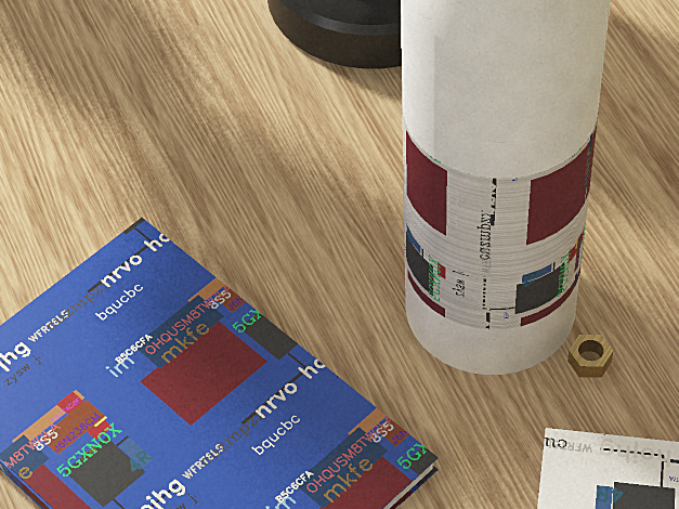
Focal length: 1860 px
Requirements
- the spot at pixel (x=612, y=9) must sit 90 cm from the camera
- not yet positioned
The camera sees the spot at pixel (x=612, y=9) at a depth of 108.2 cm.
